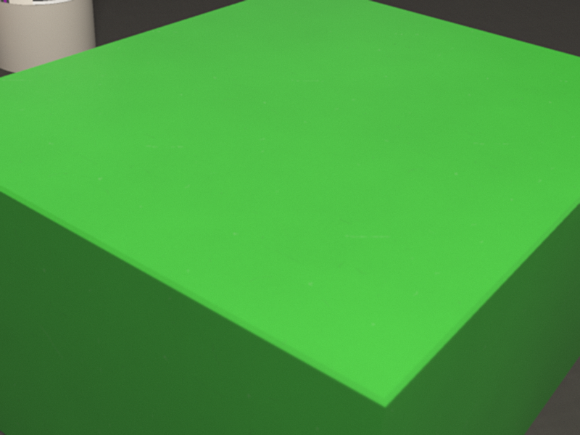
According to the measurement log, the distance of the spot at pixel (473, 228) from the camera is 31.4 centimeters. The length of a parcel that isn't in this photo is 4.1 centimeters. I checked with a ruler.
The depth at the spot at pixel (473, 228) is 31.4 centimeters.
